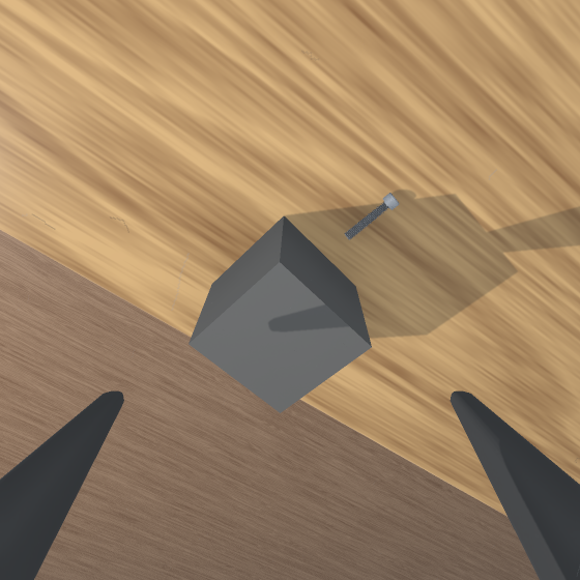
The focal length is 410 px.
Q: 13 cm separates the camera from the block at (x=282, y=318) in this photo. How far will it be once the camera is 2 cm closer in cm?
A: 11 cm
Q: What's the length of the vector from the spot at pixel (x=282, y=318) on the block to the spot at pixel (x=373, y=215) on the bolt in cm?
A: 5.4 cm
